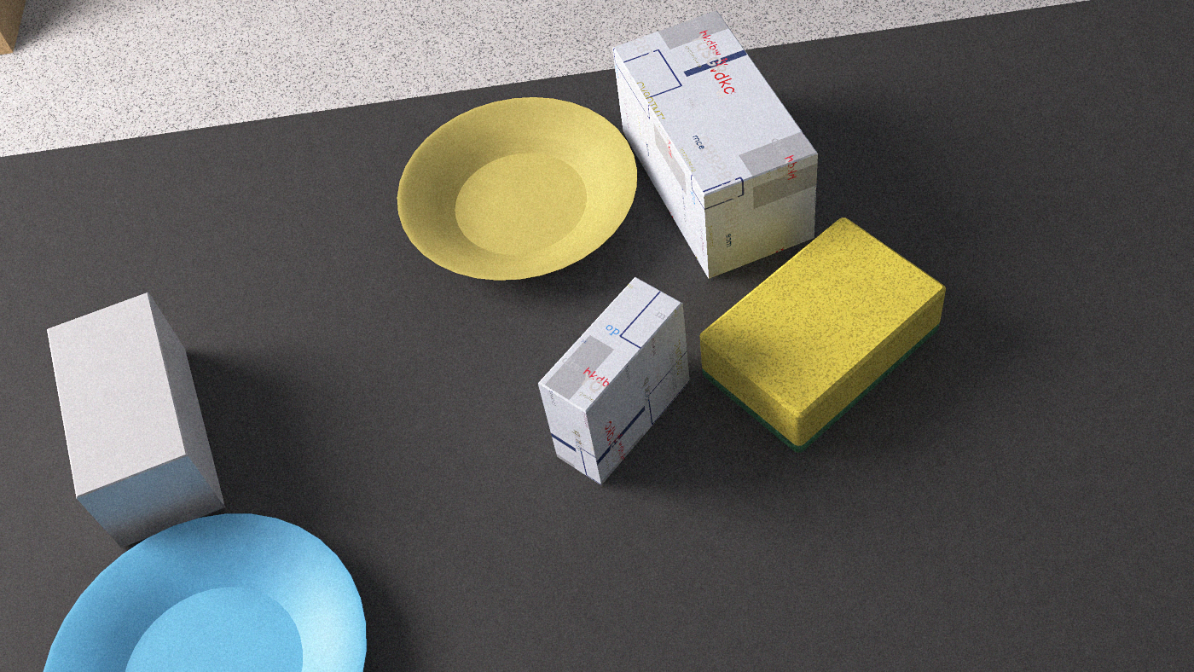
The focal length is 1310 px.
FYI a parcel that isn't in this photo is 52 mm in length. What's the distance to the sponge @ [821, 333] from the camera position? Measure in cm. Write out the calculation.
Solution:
Actual size ≈ 12.0 cm
Opposite edges: (738, 404), (902, 257)
Size in pixels = sqrt((902 - 738)^2 + (404 - 257)^2) = 220 px
Depth = focal length * actual size / size in pixels = 1310 * 12.0 / 220 = 71.5 cm
